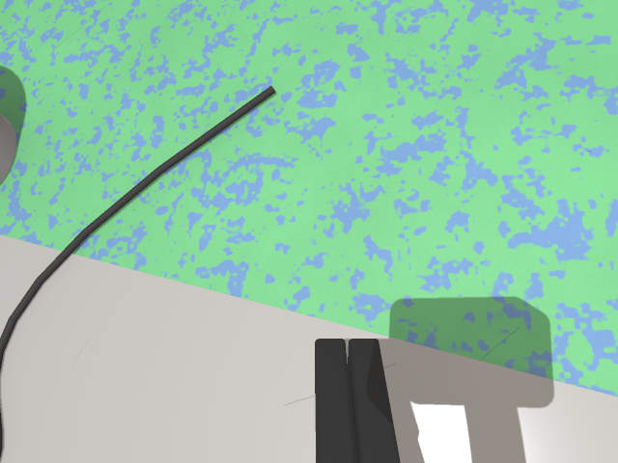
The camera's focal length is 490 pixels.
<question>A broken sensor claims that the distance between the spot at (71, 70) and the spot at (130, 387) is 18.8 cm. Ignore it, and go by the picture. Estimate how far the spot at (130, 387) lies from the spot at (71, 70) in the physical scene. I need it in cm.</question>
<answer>roughly 16.8 centimetres</answer>
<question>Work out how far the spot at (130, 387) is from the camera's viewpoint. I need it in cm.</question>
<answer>roughly 18.8 centimetres</answer>
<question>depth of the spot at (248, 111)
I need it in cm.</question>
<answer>roughly 21.4 centimetres</answer>
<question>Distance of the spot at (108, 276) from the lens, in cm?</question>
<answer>roughly 20.7 centimetres</answer>
